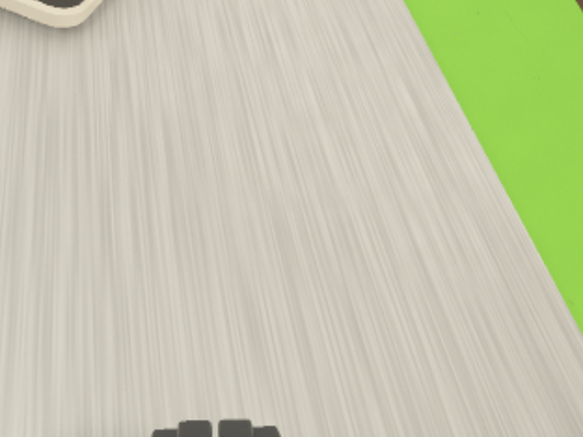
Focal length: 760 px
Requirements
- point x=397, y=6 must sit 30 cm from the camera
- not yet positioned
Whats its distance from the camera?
32 cm
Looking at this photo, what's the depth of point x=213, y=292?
20 cm
